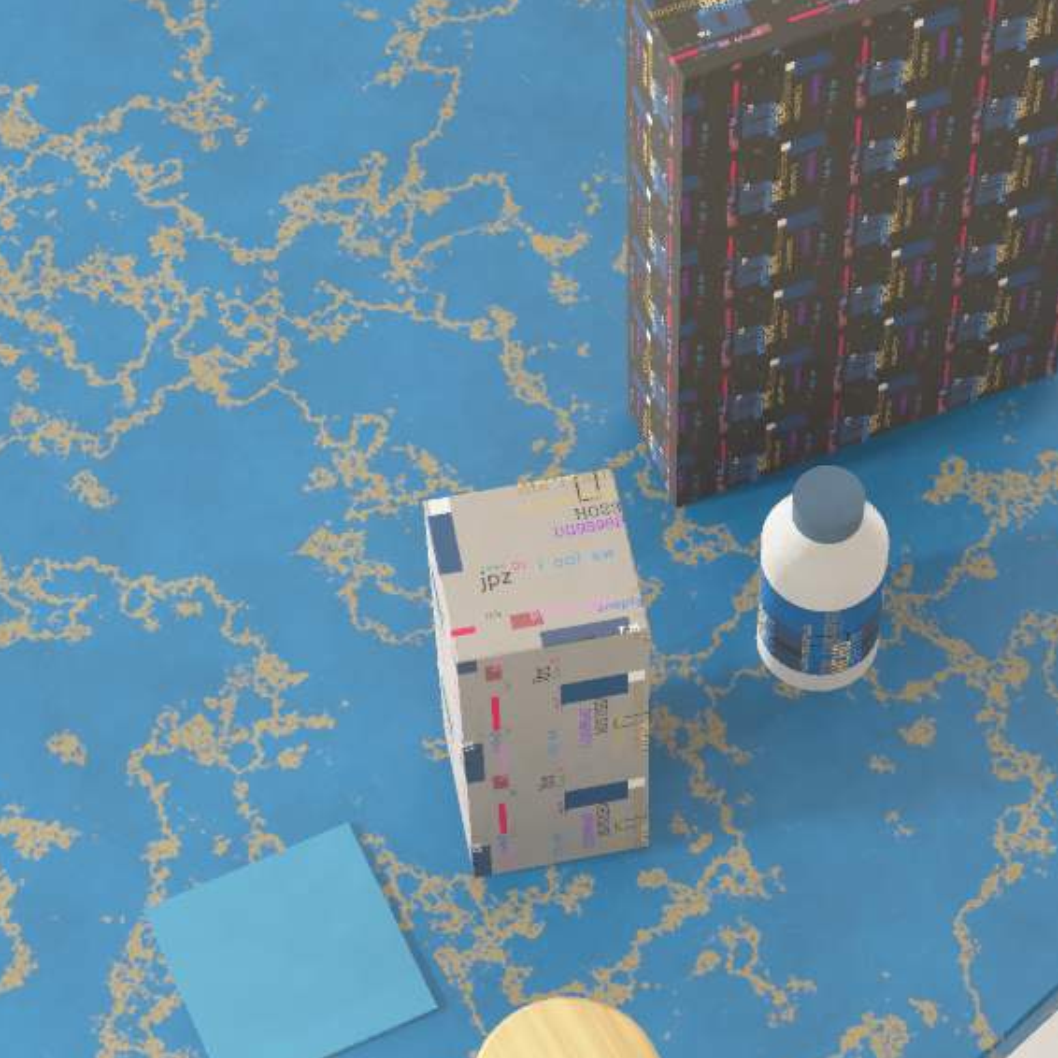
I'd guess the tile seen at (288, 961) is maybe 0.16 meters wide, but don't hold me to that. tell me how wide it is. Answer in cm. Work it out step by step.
Depth ≈ 170.8 cm
Edge pixels: (186, 1004), (392, 914)
Size in pixels = sqrt((392 - 186)^2 + (1004 - 914)^2) = 225 px
Focal length ≈ 4100 px
Actual size = depth * size in pixels / focal length = 170.8 * 225 / 4100 = 9.4 cm
